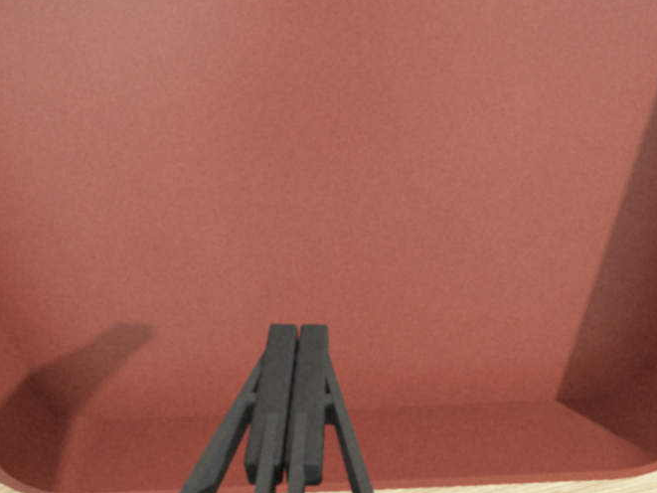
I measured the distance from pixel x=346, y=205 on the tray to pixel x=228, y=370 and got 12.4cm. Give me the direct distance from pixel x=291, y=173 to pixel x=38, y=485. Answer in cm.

21.7cm.

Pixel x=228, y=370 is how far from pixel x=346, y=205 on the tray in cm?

12.4cm.

